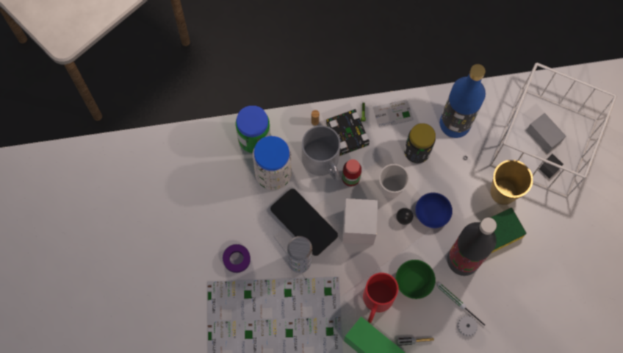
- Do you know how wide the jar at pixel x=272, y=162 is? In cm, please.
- roughly 8 cm
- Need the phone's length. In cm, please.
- roughly 16 cm
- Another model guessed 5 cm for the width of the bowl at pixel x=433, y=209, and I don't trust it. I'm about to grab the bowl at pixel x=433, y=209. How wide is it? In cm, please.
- roughly 8 cm
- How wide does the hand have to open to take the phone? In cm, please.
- roughly 7 cm
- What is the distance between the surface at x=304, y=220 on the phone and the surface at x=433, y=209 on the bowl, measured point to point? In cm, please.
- roughly 30 cm
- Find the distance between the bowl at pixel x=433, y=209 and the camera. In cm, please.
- roughly 220 cm
